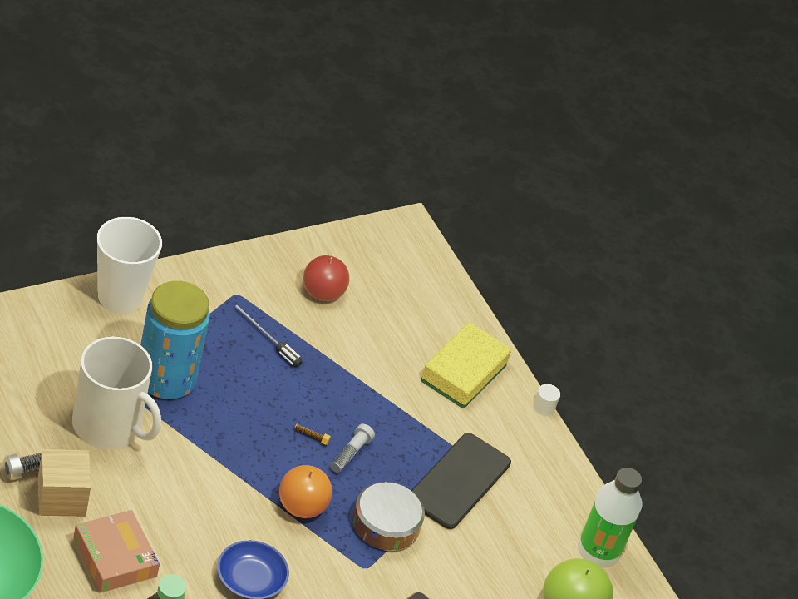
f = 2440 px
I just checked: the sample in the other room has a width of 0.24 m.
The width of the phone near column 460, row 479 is 0.07 m.
